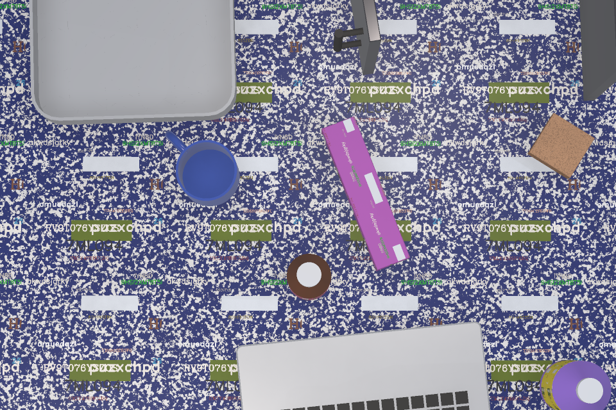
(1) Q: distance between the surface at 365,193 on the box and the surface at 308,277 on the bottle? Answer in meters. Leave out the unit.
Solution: 0.16
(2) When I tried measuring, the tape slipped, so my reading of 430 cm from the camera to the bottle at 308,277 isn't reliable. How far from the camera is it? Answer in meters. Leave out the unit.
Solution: 2.08
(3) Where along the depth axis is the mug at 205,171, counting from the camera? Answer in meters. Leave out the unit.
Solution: 2.23
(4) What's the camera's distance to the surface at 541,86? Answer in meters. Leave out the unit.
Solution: 2.24
